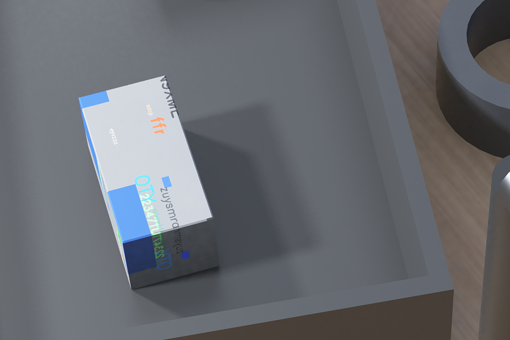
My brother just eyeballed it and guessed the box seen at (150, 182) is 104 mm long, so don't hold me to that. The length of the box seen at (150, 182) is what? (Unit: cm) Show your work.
Depth ≈ 111.4 cm
Edges: (122, 86), (179, 276)
Size in pixels = √((179 - 122)² + (276 - 86)²) = 198 px
Focal length ≈ 1990 px
Real size = depth × size in pixels / focal length = 111.4 × 198 / 1990 = 11.1 cm
